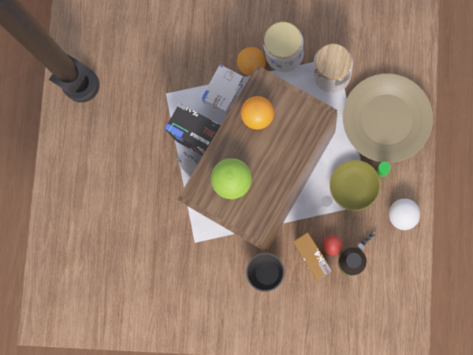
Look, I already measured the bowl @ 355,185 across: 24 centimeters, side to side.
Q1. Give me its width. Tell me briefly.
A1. 24 centimeters

